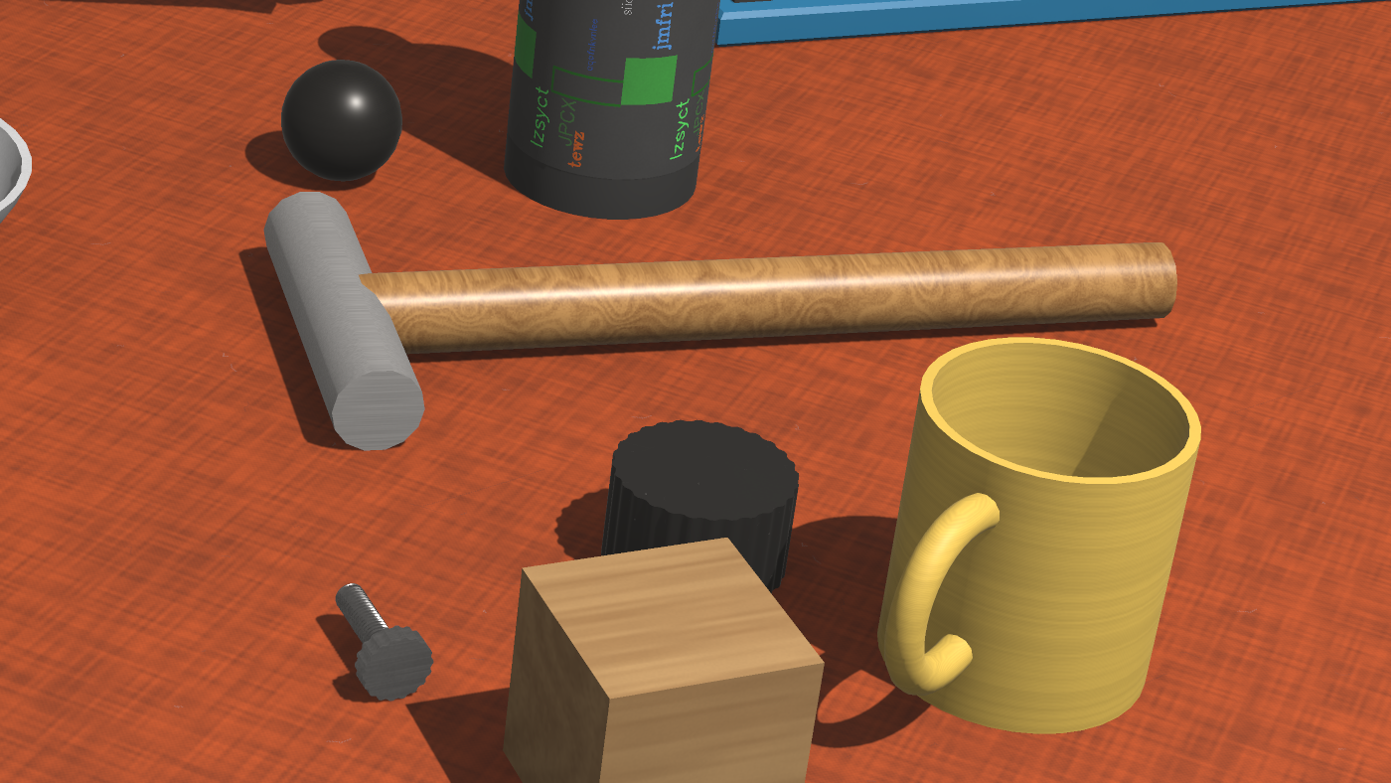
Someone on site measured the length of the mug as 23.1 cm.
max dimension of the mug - 23.1 cm
